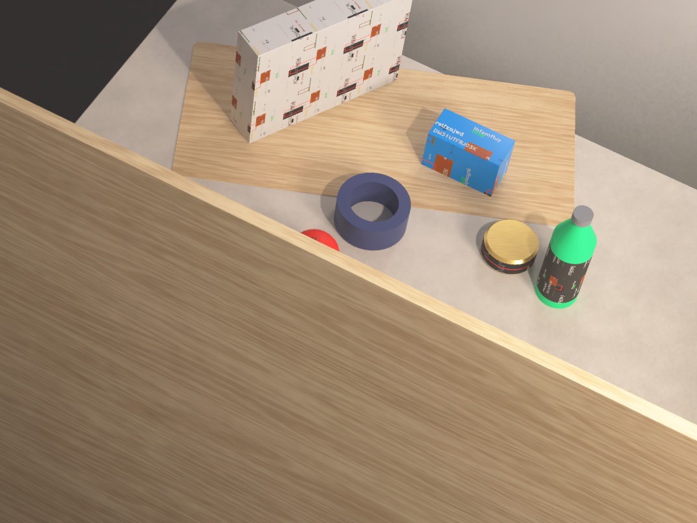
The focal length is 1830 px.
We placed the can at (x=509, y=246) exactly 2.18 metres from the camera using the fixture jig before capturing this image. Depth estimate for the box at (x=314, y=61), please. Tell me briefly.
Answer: In camera coordinates, the box at (x=314, y=61) has a depth of 2.21 metres.
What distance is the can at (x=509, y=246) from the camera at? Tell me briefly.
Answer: Along the camera's viewing axis, the can at (x=509, y=246) is 2.18 metres out.
